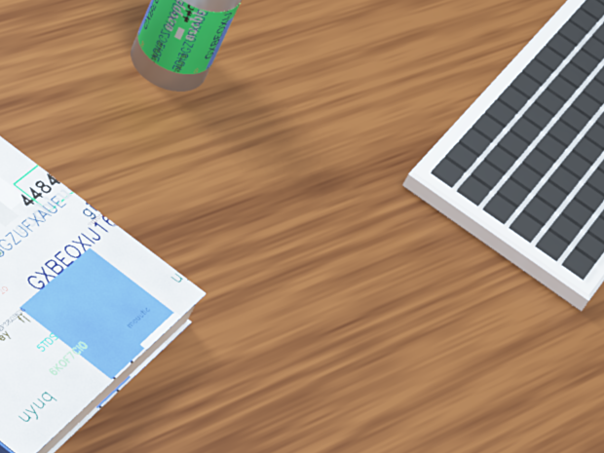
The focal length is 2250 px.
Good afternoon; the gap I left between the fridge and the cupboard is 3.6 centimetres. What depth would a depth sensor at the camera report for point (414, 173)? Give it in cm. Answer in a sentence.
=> I'd estimate 134.1 centimeters.
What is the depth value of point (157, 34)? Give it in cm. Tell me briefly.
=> 131 centimeters, roughly.
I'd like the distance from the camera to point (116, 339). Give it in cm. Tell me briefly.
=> Looks like 115.4 centimeters.
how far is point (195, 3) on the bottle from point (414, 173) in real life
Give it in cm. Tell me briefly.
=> roughly 17 centimeters
